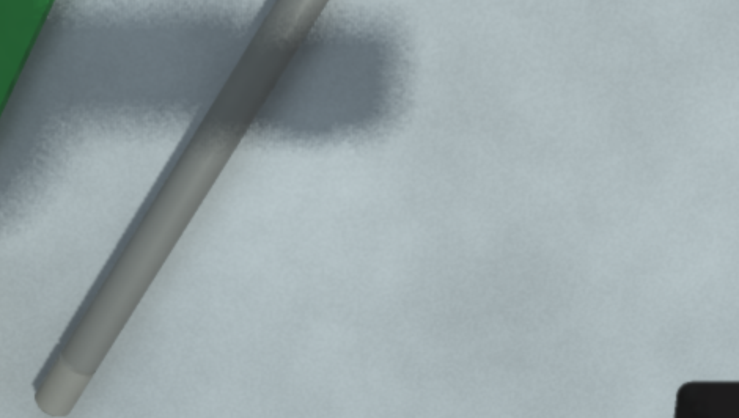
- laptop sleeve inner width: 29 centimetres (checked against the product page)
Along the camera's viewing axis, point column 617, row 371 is 21 centimetres out.
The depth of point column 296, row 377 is 20 centimetres.
